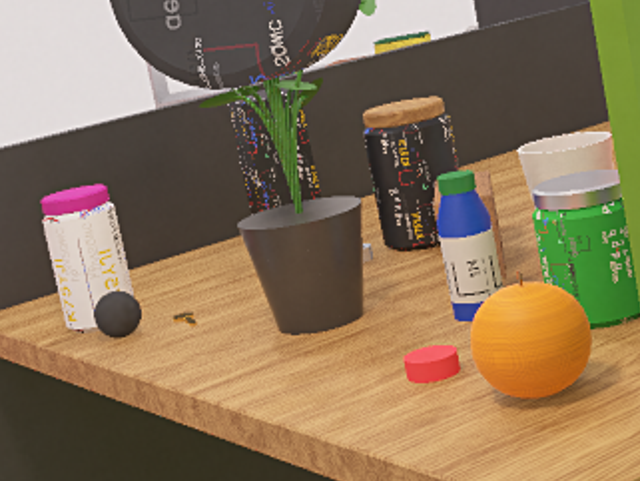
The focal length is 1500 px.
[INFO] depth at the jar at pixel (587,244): 1088 mm
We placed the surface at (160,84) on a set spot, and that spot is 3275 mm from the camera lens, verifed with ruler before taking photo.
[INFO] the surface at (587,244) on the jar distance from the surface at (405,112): 407 mm
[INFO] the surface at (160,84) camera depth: 3275 mm
